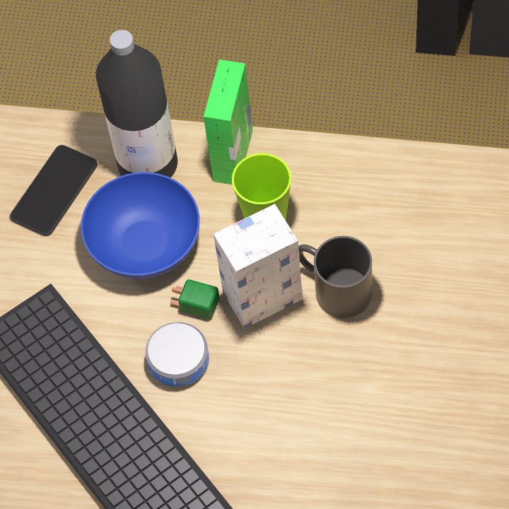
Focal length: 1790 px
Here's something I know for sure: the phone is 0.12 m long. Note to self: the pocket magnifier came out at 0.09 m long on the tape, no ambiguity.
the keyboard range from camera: 2.08 m
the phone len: 0.12 m
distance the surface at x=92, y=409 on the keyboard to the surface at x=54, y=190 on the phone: 0.31 m
